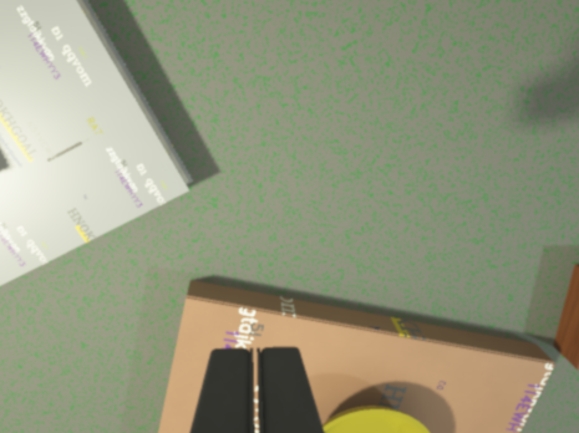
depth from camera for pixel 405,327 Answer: Close to 25.8 centimeters.
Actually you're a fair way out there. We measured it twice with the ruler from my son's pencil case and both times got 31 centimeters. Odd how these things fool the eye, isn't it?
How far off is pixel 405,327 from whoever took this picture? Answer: From what you told me, 31 centimeters.
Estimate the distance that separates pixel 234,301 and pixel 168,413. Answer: Straight line: 10 centimeters.
